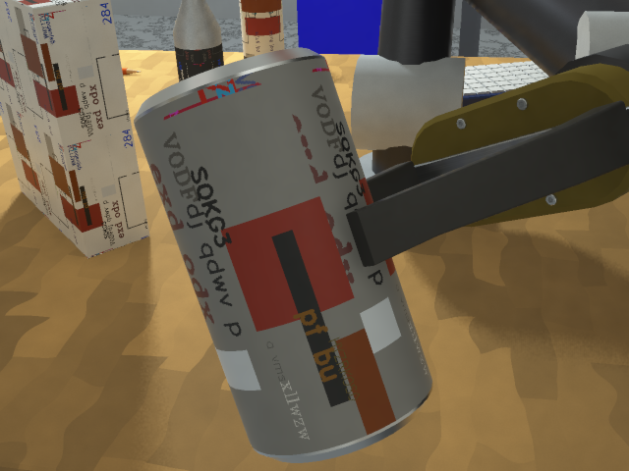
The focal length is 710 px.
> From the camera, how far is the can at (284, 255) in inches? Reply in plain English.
8.1 inches from the camera.
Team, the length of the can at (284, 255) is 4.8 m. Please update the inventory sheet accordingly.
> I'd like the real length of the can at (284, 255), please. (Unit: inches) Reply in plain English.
I think there's been a mix-up: it looks like 4.8 inches, not 4.8 m.
